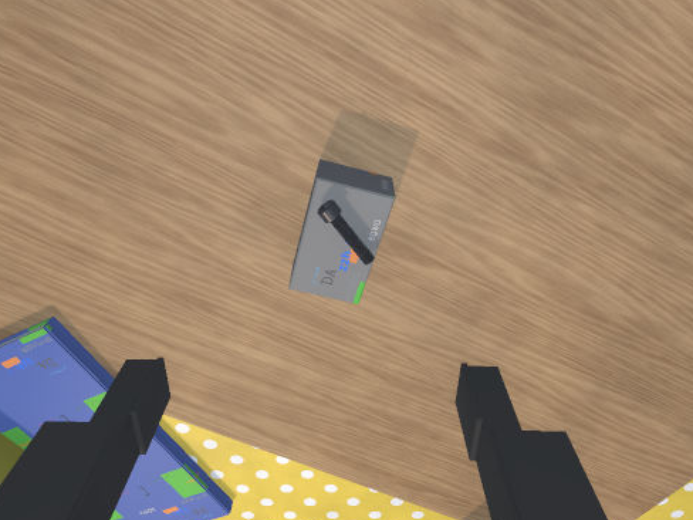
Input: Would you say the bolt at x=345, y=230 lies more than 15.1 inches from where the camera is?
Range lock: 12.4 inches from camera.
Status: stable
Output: no
